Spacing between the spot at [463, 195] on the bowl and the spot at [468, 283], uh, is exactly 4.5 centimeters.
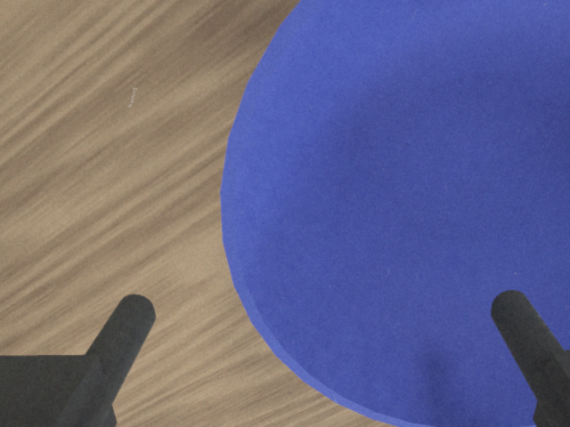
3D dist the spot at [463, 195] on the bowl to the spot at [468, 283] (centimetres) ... 4.5
